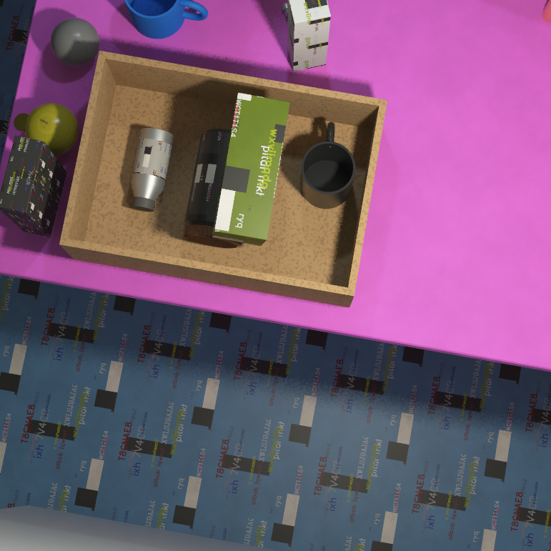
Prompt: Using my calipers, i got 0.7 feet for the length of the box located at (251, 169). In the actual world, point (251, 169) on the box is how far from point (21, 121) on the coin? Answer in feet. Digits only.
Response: 1.5

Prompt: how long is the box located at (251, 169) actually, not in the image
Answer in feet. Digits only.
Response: 0.7

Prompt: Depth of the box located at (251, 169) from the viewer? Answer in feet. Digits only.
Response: 6.3

